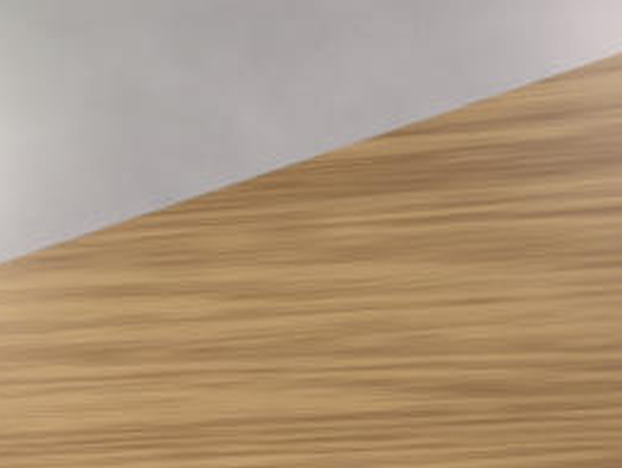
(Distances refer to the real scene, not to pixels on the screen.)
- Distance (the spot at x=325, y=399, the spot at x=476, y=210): 11.8 cm
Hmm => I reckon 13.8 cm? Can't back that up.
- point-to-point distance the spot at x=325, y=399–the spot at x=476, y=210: 11.8 cm
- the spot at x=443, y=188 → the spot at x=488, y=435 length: 14.7 cm
